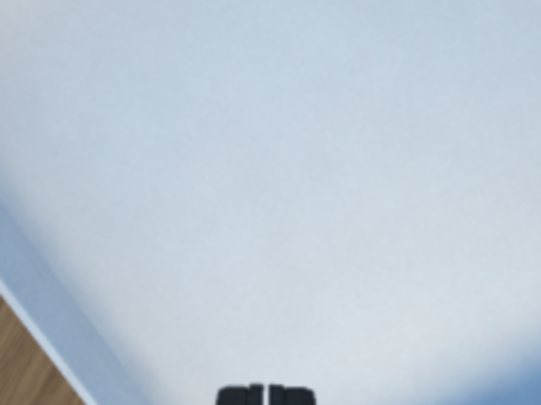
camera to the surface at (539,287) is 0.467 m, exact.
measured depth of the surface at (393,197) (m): 0.444
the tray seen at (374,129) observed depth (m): 0.428
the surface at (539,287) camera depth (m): 0.467
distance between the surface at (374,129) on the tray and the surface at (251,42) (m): 0.088
